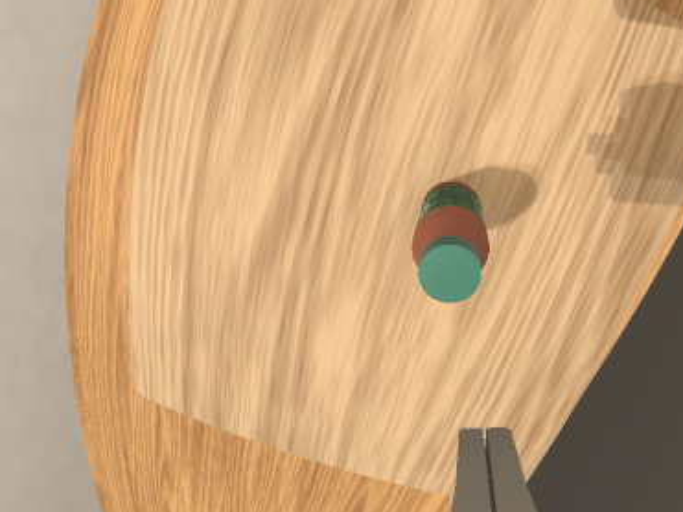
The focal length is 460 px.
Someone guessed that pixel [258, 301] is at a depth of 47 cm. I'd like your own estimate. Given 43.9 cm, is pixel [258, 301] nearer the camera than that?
Yes.
